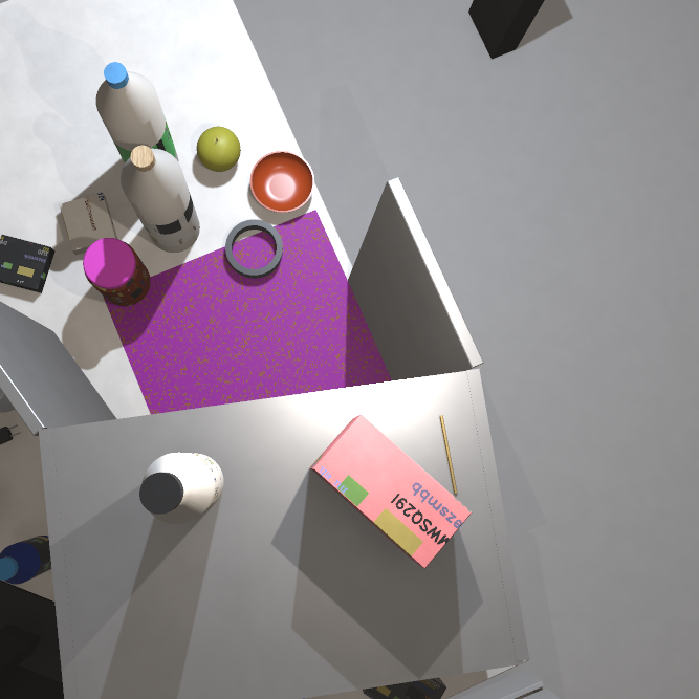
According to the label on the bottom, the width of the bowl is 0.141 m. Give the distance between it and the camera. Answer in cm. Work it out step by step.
Physical size ≈ 14.1 cm (your figure)
Opposite edges: (250, 181), (313, 181)
Size in pixels = 313 - 250 = 63 px
Focal length ≈ 760 px
Distance from the camera = focal length × physical size / size in pixels = 760 × 14.1 / 63 = 170.1 cm
